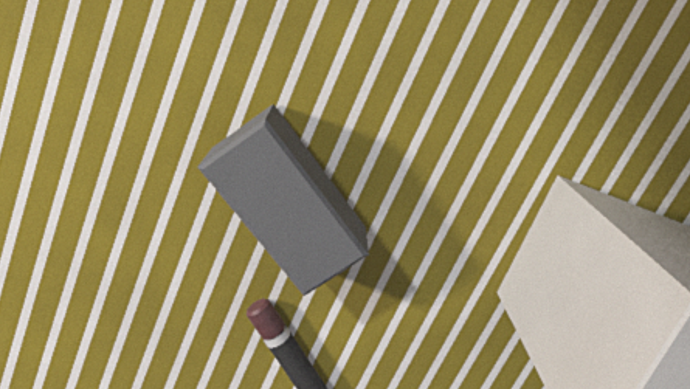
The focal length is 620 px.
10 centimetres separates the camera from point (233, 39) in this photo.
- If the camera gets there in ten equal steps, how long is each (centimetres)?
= 1
